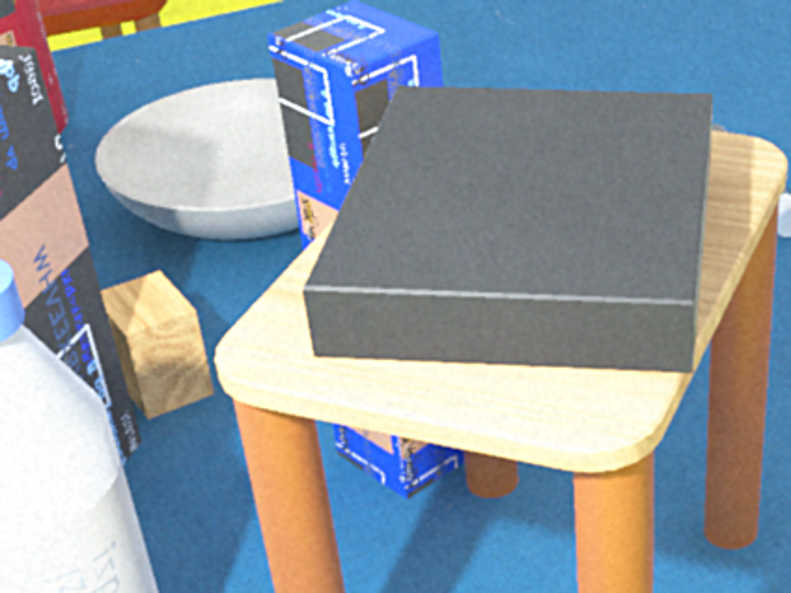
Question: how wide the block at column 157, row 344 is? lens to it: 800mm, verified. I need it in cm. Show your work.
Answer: Depth = 80.0 cm (given)
Edges: (120, 354), (199, 332)
Span in pixels = sqrt((199 - 120)^2 + (354 - 332)^2) = 82 px
Focal length ≈ 1480 px
Real span = depth * span in pixels / focal length = 80.0 * 82 / 1480 = 4.4 cm
